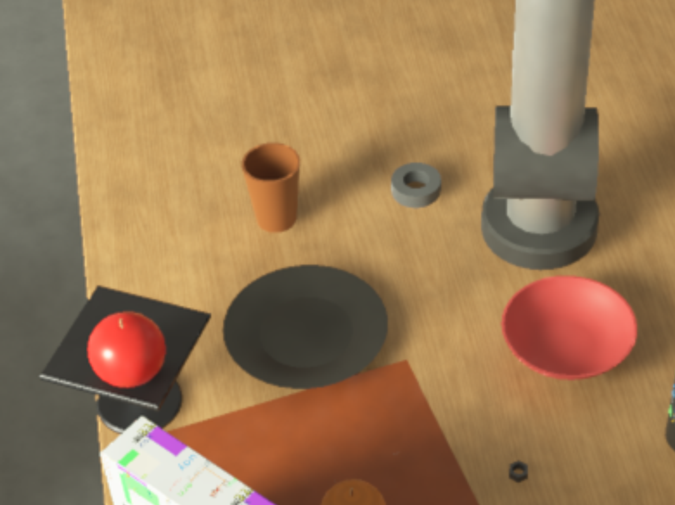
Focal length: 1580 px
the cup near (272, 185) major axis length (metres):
0.1
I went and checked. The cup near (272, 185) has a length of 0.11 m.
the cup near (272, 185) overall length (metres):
0.11
